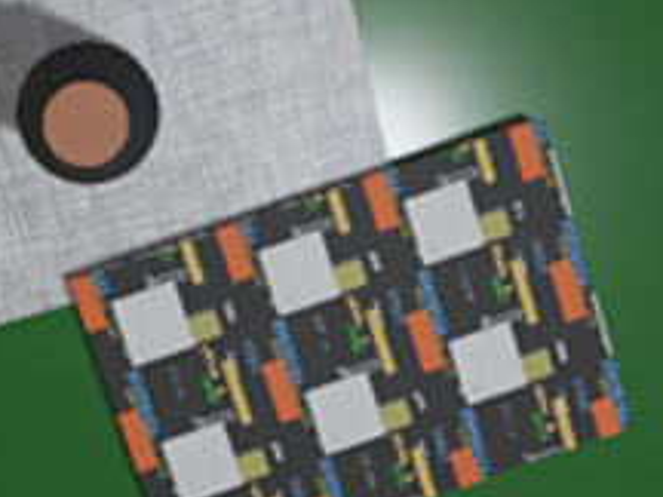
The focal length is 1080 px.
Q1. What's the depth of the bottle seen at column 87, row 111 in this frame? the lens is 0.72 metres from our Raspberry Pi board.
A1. ~0.374 metres

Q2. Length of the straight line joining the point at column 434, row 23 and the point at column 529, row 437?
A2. ~0.218 metres

